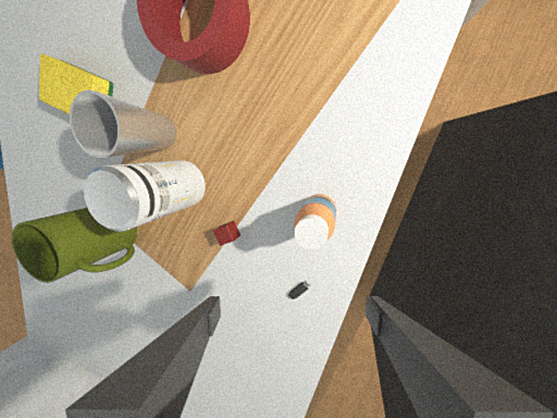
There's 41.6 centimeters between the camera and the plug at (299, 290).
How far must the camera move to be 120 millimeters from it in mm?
296 millimeters.

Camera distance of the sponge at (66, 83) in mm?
404 millimeters.

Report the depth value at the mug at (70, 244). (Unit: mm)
371 millimeters.

